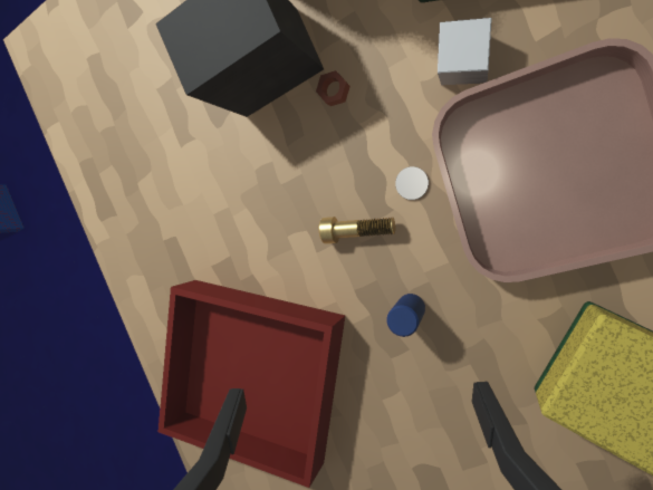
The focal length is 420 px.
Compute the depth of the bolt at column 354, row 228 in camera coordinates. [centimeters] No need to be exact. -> Close to 23 centimetres.
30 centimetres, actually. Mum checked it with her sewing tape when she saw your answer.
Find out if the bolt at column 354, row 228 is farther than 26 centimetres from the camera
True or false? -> true
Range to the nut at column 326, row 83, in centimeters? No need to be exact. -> The depth is 31 centimetres.
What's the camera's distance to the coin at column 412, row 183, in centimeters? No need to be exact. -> The depth is 30 centimetres.
